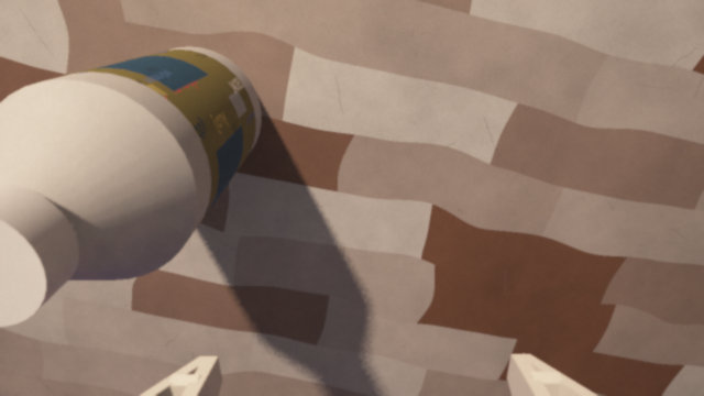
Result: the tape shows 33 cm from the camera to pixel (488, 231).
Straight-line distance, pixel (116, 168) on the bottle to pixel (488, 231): 25.2 cm.
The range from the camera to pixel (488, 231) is 33 cm.
